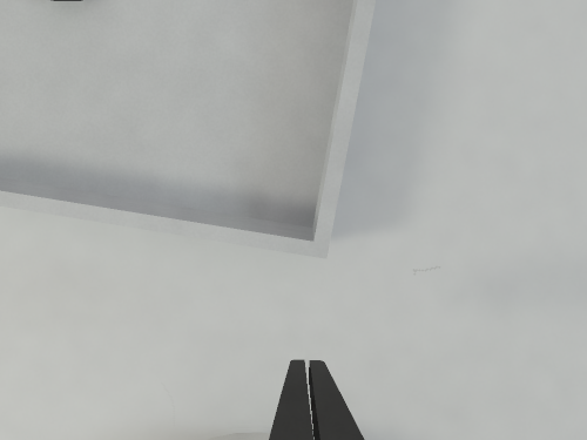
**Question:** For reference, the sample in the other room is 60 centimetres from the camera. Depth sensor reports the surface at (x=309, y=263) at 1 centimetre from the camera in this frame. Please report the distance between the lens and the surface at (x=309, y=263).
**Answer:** That 1 centimetre doesn't fit this picture. I'd estimate 18 centimetres.

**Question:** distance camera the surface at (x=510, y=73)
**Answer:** 17 centimetres

